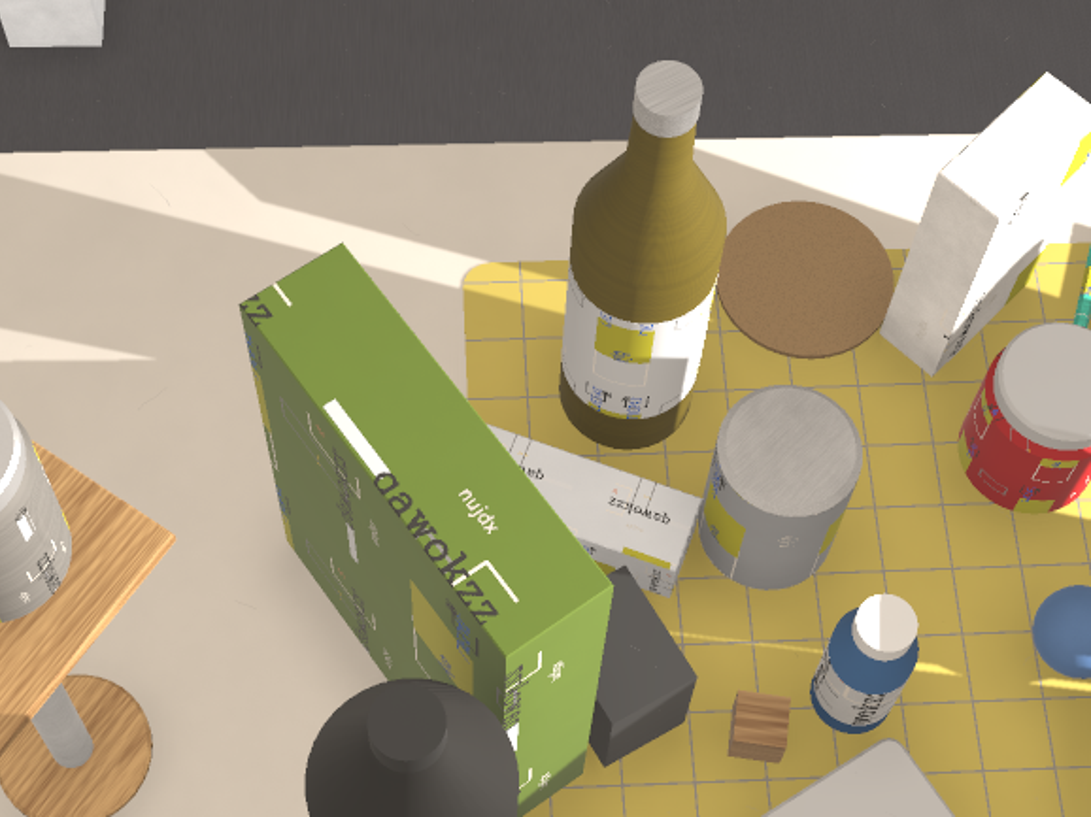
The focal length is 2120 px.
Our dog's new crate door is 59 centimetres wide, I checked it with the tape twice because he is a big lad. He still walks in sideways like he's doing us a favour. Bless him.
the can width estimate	7 centimetres
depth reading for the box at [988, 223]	107 centimetres
